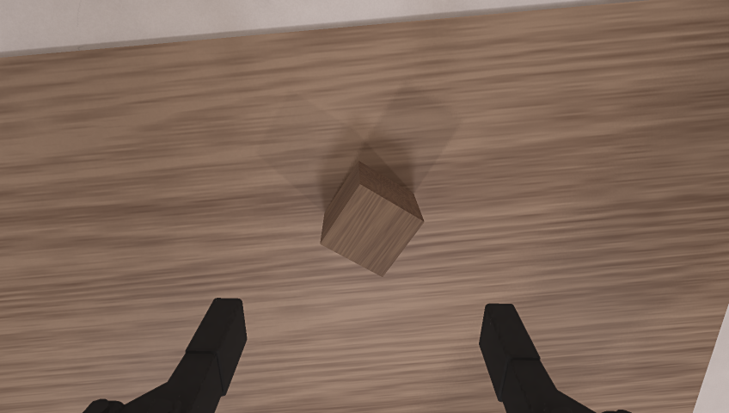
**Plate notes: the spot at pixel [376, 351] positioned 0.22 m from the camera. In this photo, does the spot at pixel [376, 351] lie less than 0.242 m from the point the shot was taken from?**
Yes.

